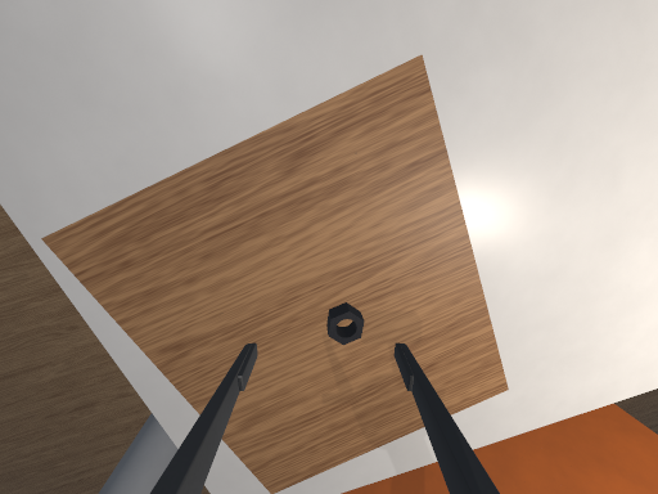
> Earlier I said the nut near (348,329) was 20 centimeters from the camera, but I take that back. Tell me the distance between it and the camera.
22.4 centimeters
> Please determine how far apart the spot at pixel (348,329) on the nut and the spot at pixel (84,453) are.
158.8 centimeters
